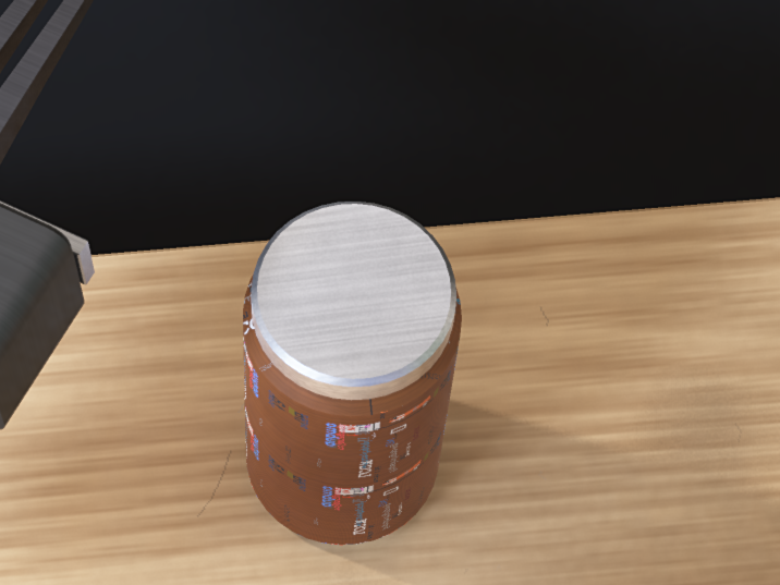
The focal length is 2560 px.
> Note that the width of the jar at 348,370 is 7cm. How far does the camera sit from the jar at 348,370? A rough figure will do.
About 82cm.
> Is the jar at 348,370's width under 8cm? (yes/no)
Yes.
